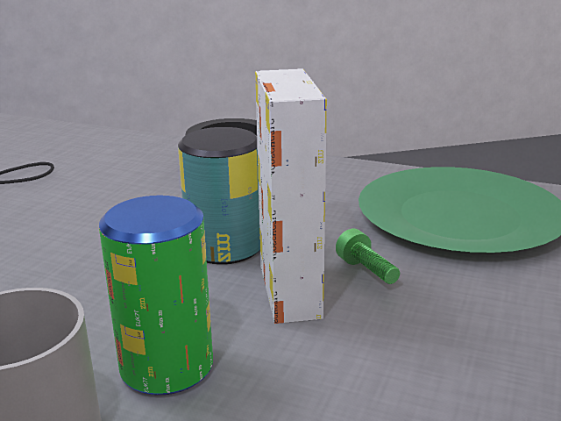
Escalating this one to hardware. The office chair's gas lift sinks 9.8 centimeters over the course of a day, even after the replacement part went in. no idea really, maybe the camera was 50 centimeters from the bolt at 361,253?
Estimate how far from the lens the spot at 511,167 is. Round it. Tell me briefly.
Maybe 309 centimeters.
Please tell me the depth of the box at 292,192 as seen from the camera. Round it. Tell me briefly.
Around 48 centimeters.
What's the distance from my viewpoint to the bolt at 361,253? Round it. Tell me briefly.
59 centimeters.
